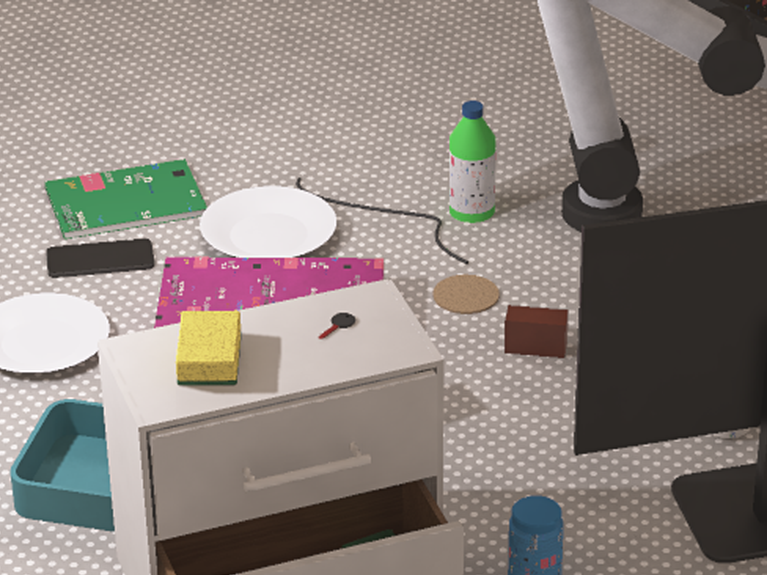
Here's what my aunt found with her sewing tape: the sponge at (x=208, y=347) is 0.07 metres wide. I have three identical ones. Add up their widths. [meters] 0.21 metres
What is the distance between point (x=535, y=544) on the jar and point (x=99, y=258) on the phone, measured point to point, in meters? approx. 0.95 metres
